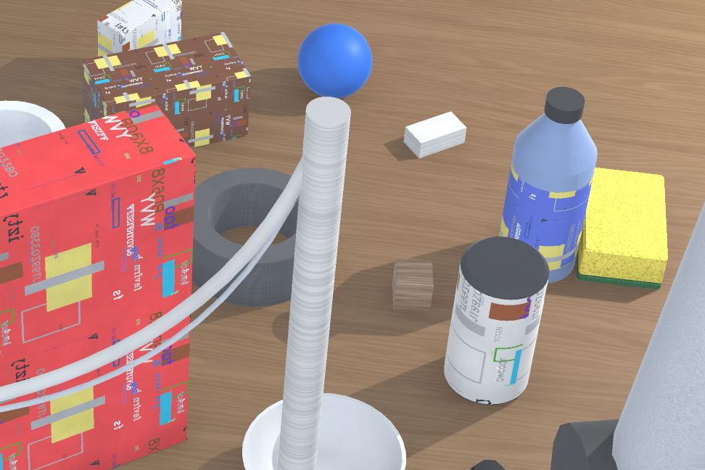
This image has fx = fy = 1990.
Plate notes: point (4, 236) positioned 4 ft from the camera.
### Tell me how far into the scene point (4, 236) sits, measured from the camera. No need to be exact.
4 ft, as you mentioned.

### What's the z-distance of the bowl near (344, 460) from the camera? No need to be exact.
5 ft.

